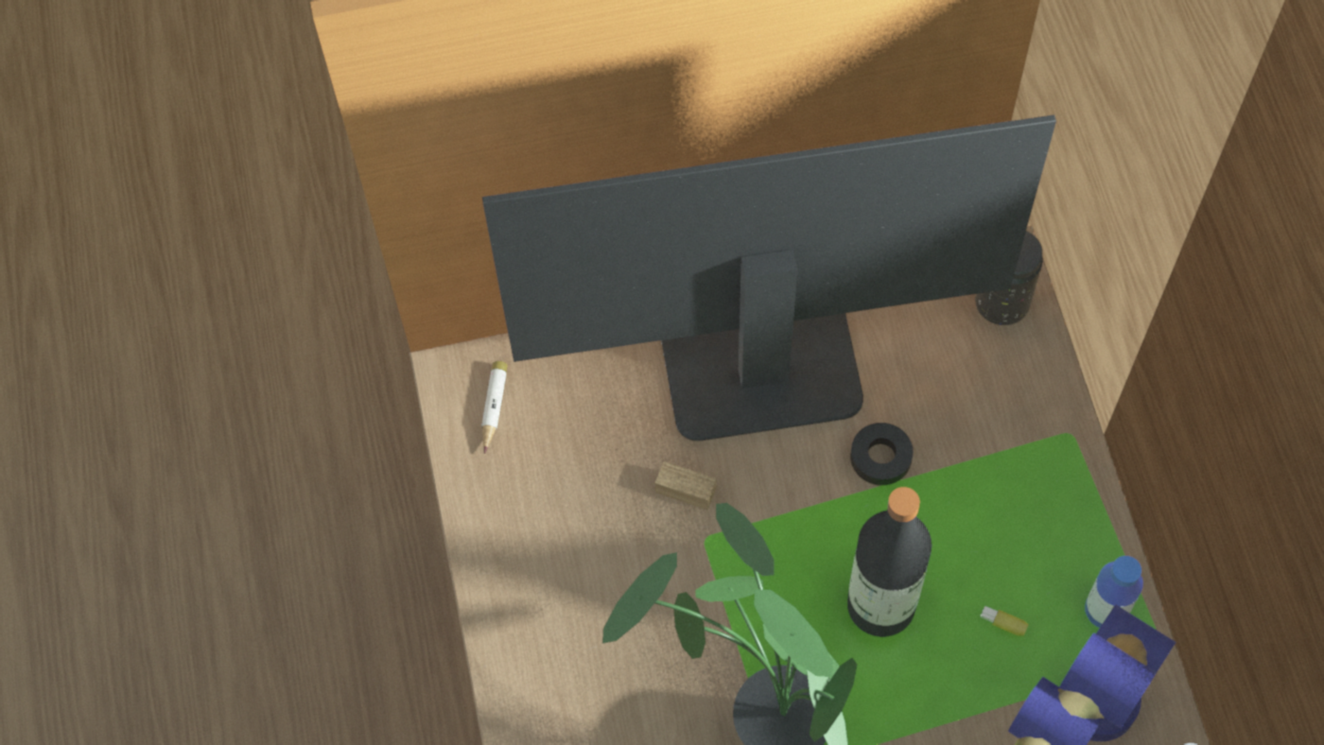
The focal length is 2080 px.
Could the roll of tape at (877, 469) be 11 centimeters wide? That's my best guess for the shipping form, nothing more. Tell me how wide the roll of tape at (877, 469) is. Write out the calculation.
Distance from the camera ≈ 236.6 cm
Edges: (850, 454), (913, 454)
Apparent size = 913 - 850 = 63 px
Real size = distance from the camera · apparent size / focal length = 236.6 · 63 / 2080 = 7.2 cm
